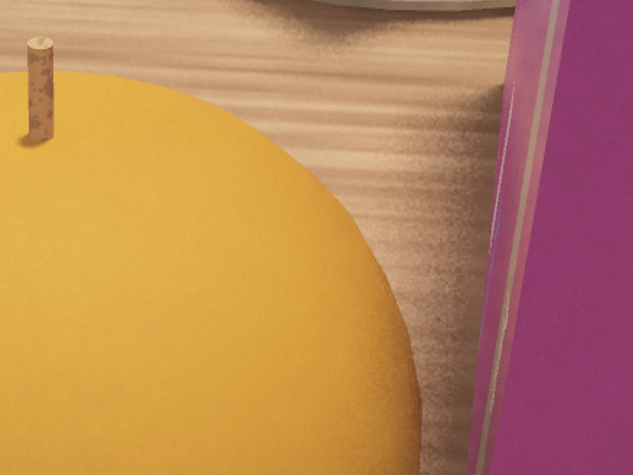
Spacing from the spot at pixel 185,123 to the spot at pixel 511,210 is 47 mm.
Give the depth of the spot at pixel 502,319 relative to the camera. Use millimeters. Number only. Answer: 187
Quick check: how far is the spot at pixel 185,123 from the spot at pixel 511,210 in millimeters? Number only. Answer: 47
